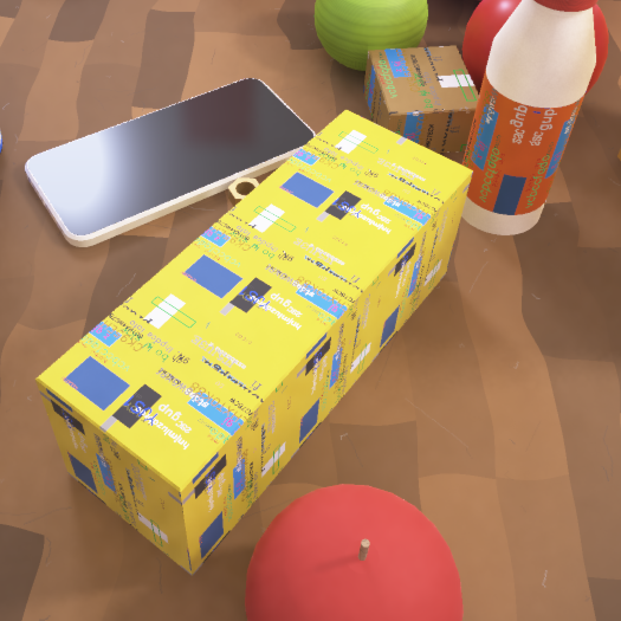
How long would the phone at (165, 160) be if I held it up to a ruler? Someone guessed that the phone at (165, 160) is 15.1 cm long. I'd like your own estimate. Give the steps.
Distance ≈ 45.8 cm
Endpoints: (46, 207), (287, 107)
Size in pixels = √((287 - 46)² + (207 - 107)²) = 261 px
Focal length ≈ 830 px
Actual size = distance × size in pixels / focal length = 45.8 × 261 / 830 = 14.4 cm
